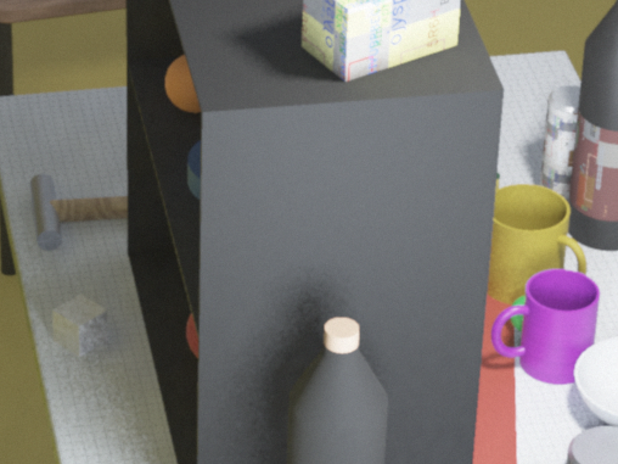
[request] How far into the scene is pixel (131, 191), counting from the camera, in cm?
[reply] 311
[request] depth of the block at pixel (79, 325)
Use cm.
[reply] 299
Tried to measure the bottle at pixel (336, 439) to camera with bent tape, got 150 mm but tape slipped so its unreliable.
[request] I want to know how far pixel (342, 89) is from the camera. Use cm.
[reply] 253
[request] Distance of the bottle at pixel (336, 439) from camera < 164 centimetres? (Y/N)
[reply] N
